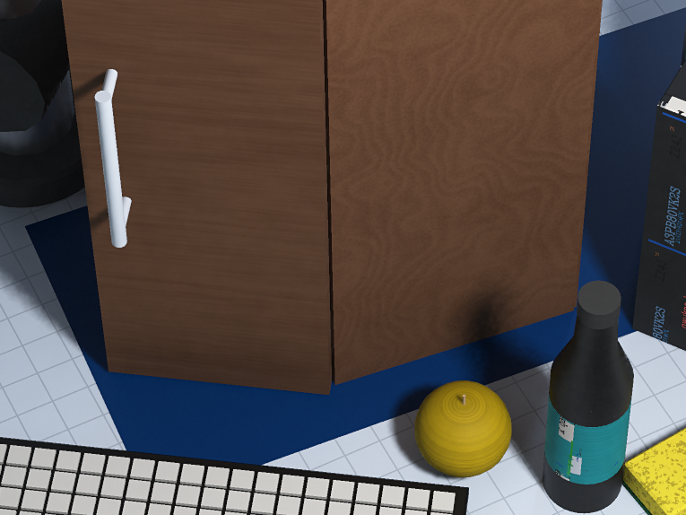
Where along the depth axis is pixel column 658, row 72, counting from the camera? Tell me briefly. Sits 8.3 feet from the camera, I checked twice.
The range from the camera to pixel column 658, row 72 is 8.3 feet.
